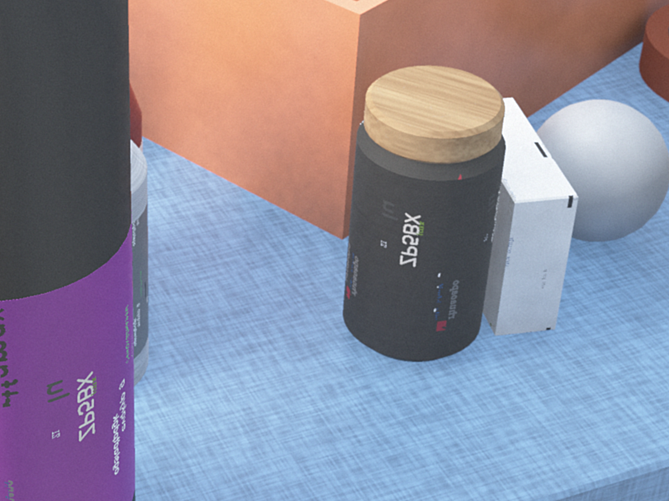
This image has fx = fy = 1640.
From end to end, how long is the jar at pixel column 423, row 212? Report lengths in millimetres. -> 125 millimeters
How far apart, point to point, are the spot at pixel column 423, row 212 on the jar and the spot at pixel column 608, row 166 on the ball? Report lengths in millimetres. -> 128 millimeters
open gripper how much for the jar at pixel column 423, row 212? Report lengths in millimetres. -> 59 millimeters
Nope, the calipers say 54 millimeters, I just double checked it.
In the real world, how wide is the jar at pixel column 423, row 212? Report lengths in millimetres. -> 54 millimeters
